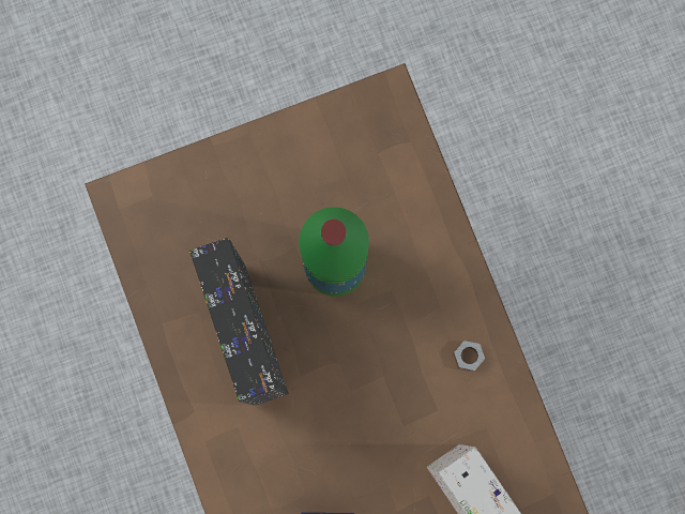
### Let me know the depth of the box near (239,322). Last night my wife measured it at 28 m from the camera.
That 28 m doesn't fit this picture. I'd estimate 1.46 m.

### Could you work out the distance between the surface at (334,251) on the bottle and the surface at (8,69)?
1.46 m

